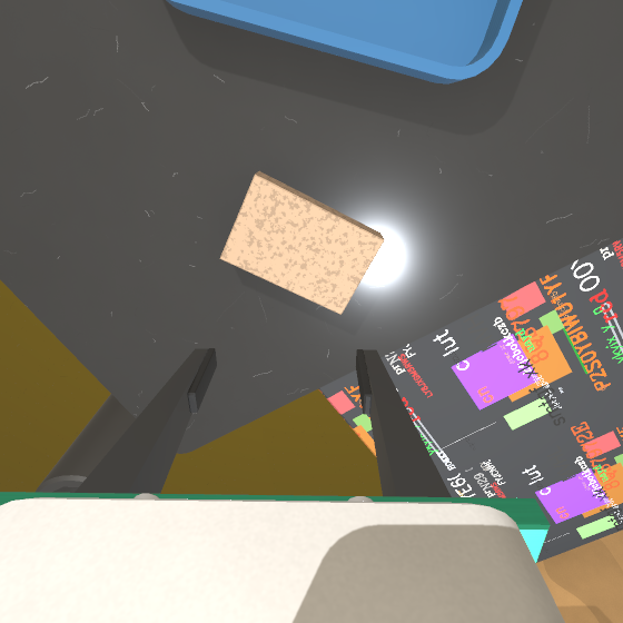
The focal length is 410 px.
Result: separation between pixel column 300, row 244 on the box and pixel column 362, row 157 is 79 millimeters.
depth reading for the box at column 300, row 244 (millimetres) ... 306
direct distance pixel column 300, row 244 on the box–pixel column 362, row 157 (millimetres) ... 79
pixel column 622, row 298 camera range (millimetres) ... 346
